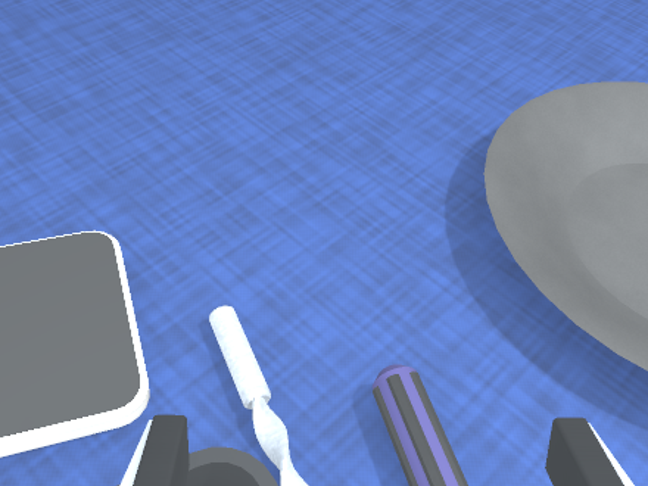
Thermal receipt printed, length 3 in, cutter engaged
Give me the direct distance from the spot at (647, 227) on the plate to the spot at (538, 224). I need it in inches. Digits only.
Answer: 1.9
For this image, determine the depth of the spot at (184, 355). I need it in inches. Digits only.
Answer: 8.8
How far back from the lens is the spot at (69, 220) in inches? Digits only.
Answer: 10.1
